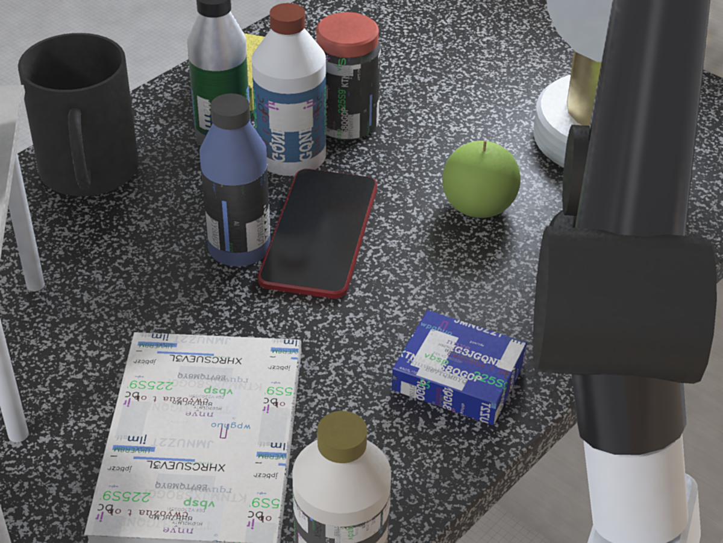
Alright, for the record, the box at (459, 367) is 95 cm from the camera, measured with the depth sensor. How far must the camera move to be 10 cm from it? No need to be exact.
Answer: 85 cm.
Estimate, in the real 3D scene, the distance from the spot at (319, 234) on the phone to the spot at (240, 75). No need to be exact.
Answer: Approx. 17 cm.
